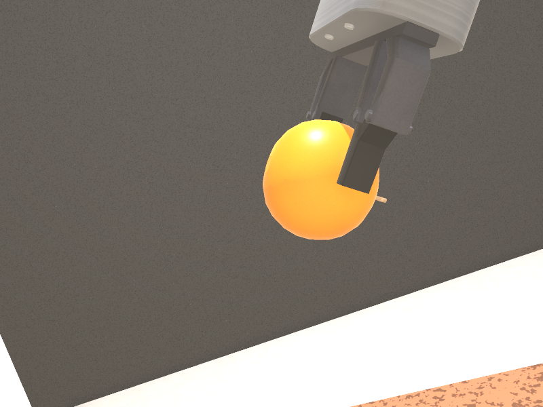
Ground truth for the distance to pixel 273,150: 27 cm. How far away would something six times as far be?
162 cm
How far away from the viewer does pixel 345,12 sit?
23.5 cm
